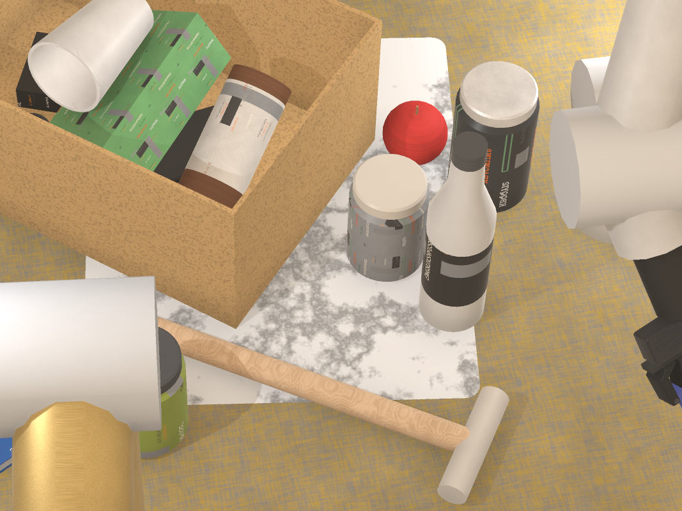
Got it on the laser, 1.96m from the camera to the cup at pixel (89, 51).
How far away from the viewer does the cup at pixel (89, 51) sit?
1.96m
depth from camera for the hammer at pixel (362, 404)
1.93m
